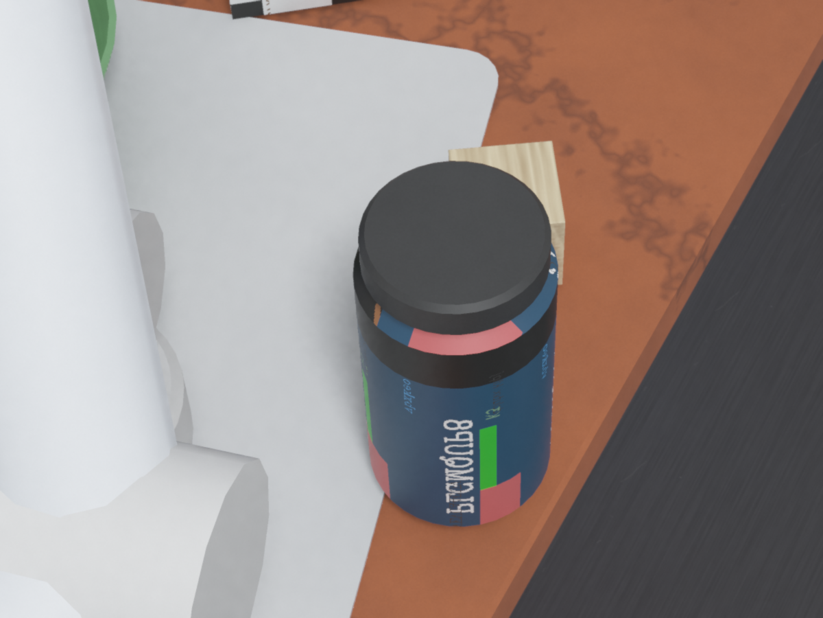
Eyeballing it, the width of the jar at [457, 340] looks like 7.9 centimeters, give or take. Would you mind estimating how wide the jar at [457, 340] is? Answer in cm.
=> about 6.3 centimeters
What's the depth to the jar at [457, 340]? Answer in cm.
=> about 61.2 centimeters
